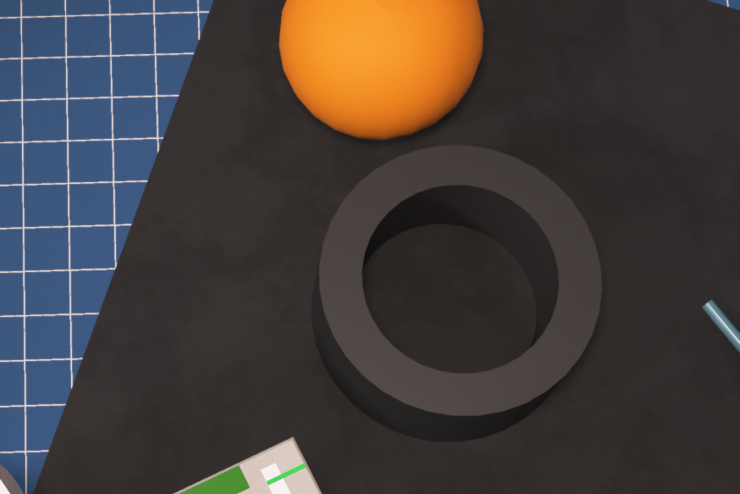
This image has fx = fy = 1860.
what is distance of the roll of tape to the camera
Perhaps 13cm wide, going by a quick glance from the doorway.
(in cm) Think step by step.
True size: about 10.8 cm
Edge pixels: (342, 202), (560, 380)
Size in the image = sqrt((560 - 342)^2 + (380 - 202)^2) = 281 px
Depth = focal length * true size / size in the image = 1860 * 10.8 / 281 = 71.5 cm
